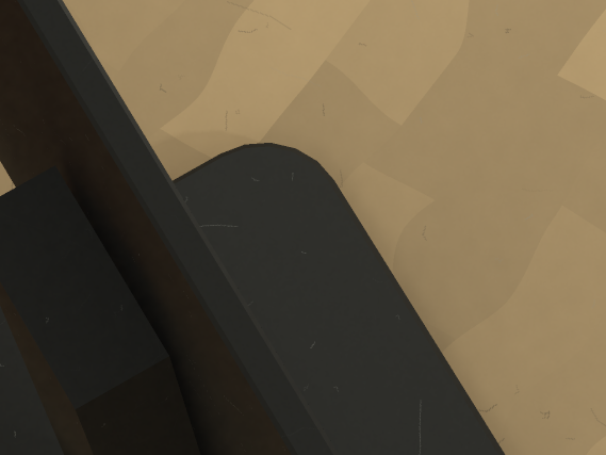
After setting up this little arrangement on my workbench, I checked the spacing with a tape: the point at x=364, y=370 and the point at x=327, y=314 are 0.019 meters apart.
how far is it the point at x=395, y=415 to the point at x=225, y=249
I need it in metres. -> 0.067 meters
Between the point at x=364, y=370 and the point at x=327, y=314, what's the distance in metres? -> 0.019 meters
